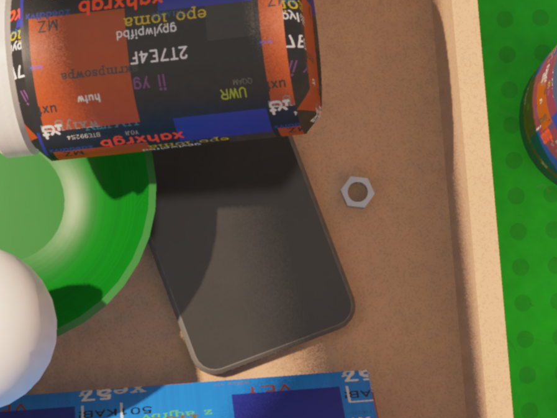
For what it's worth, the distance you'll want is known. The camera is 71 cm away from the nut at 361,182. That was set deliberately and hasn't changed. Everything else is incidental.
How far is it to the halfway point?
35.5 cm

